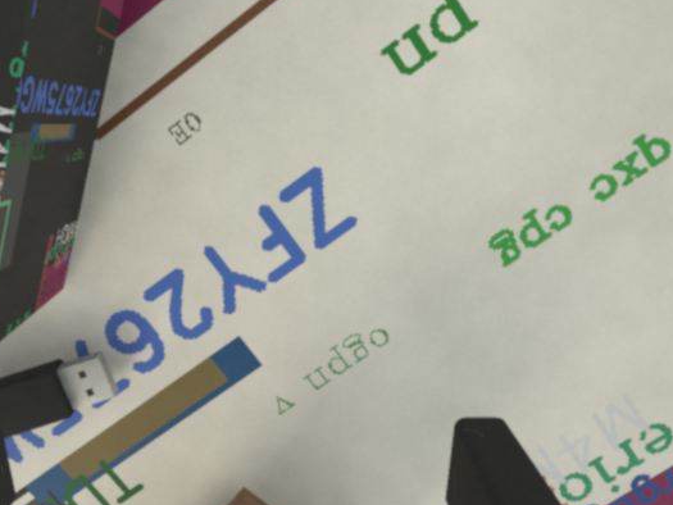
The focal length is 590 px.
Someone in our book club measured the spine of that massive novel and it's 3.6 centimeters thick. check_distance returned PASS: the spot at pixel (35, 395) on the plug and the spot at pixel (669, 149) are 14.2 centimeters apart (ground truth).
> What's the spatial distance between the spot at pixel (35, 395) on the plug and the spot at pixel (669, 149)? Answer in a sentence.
You said it's 14.2 centimeters.
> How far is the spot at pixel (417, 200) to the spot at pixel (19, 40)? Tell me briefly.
8.2 centimeters
